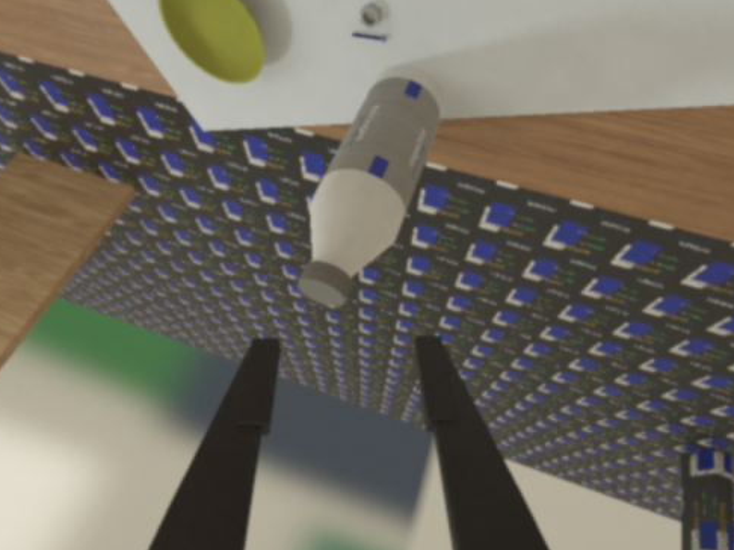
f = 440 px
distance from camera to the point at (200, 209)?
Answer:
~208.2 cm
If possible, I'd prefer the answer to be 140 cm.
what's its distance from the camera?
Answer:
~208.2 cm
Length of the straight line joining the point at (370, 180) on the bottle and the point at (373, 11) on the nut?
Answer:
~11.8 cm
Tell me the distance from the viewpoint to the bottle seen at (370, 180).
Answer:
~26.6 cm
